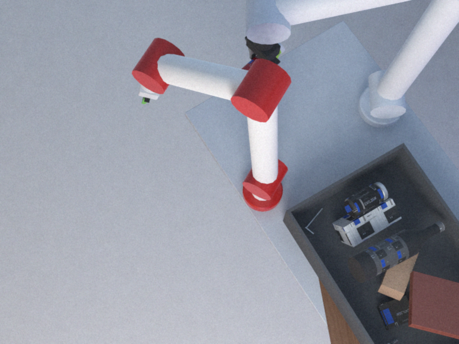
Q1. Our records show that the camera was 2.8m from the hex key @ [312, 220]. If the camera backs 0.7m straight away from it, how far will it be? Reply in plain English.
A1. That would be 3.5m.

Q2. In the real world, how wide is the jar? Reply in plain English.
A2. 0.07m

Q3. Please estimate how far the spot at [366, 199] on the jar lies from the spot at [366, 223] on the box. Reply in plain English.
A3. I get 0.09m.

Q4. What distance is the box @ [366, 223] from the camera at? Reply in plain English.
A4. That's 2.68m.

